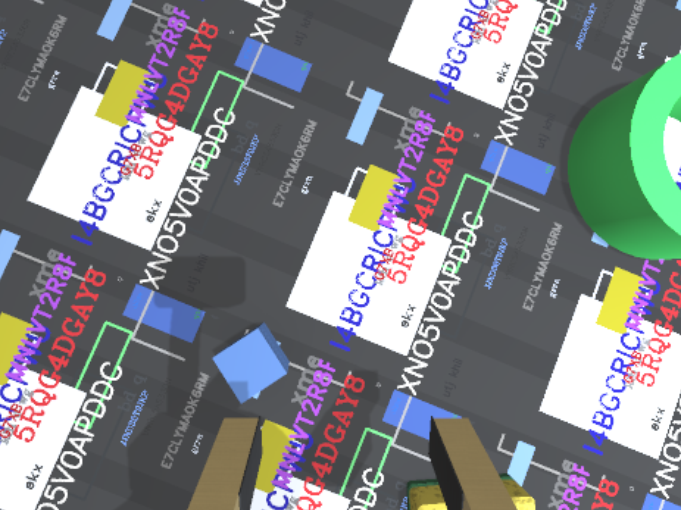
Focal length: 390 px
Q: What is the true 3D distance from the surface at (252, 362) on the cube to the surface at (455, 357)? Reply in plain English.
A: The distance from the surface at (252, 362) on the cube to the surface at (455, 357) is 0.12 metres.
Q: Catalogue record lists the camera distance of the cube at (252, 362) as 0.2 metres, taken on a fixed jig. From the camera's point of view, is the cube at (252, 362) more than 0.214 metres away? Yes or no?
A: No
